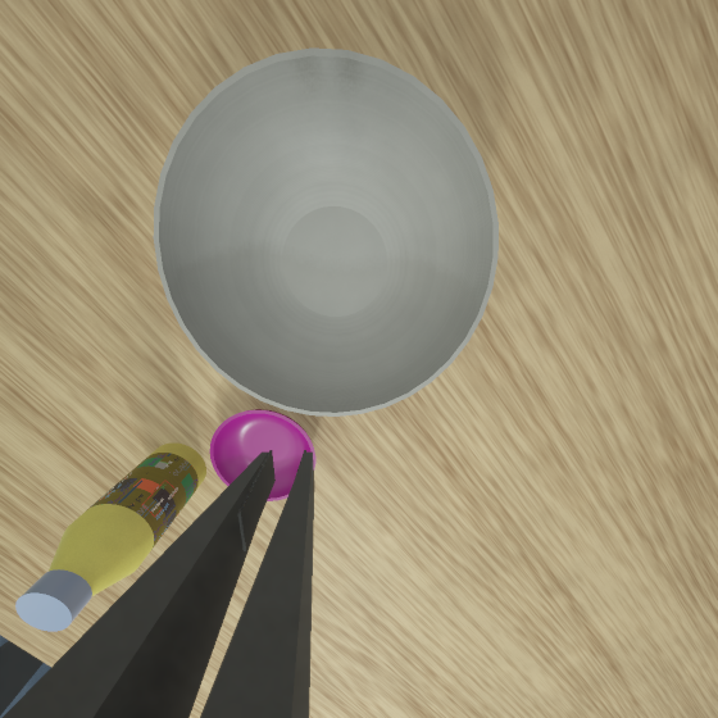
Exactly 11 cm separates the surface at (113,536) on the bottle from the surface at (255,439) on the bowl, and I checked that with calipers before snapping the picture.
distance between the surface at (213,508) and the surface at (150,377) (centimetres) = 22.3
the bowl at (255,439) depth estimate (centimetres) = 27.1
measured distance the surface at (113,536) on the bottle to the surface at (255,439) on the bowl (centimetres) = 11
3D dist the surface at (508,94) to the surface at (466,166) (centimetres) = 8.6
